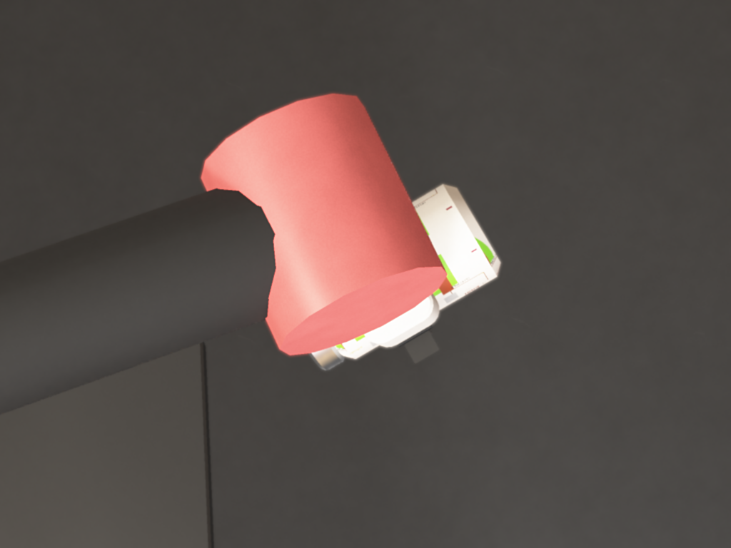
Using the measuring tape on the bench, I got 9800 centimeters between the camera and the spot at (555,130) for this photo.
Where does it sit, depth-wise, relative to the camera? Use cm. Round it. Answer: I think there's been a mix-up: it looks like 202 centimeters, not 9800 centimeters.
